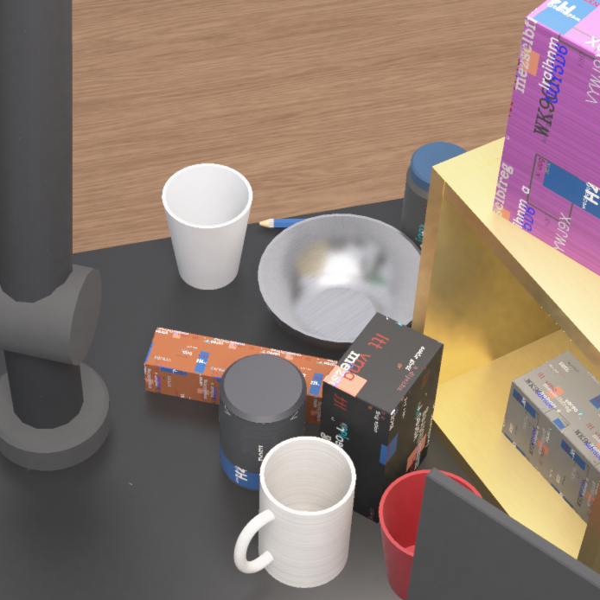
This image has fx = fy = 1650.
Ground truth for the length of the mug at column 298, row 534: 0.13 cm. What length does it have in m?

I think there's been a mix-up: it looks like 0.13 m, not 0.13 cm.

